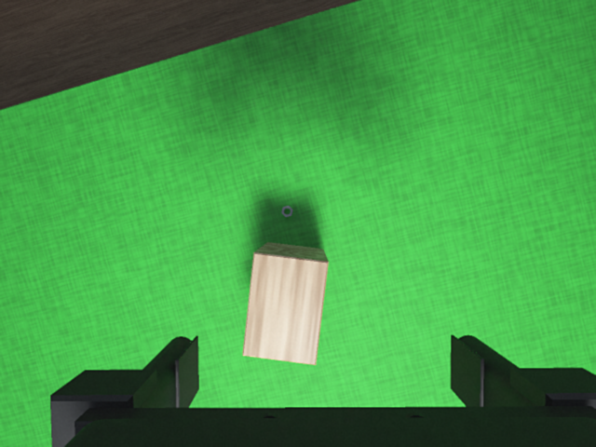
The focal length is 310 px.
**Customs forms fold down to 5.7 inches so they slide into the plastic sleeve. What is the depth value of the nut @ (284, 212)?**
11.6 inches.

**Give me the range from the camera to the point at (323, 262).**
8.6 inches.

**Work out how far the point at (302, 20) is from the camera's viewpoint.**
11.3 inches.

